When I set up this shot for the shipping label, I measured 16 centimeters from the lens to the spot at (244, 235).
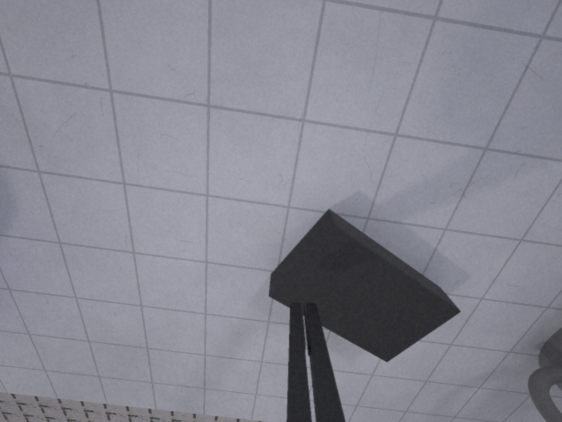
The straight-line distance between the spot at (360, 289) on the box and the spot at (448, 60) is 13.2 centimeters.
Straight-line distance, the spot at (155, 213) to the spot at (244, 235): 6.1 centimeters.
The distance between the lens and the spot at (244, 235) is 16 centimeters.
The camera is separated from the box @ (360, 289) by 14.7 centimeters.
